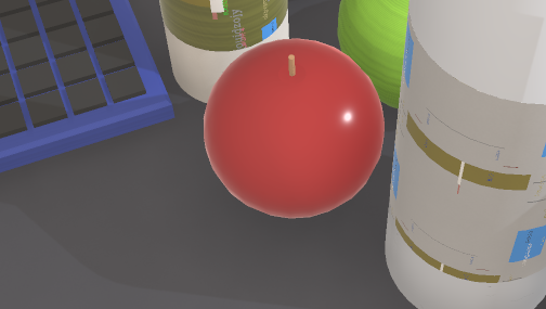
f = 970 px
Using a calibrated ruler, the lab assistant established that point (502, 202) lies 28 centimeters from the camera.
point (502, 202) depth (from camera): 28 centimeters.
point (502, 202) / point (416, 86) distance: 4.4 centimeters.
